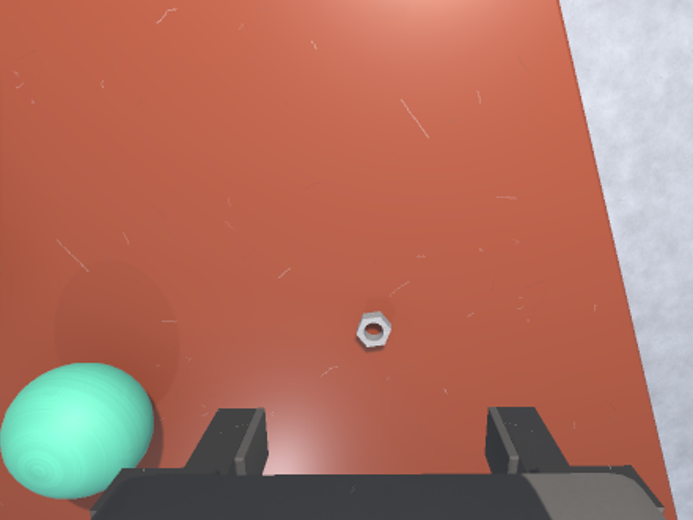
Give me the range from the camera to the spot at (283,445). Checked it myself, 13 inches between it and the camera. 13 inches
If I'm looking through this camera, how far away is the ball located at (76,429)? around 10.1 inches
